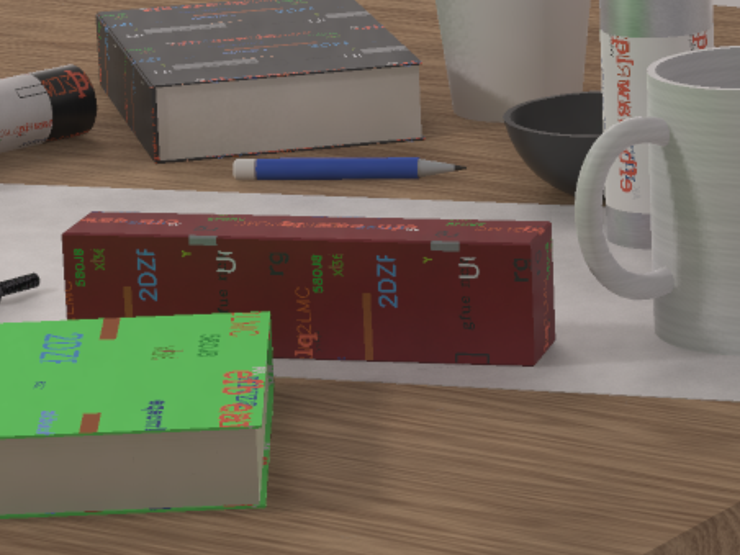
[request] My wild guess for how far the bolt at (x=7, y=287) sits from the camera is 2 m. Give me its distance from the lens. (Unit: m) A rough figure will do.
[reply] 1.7 m
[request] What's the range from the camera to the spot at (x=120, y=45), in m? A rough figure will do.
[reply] 2 m
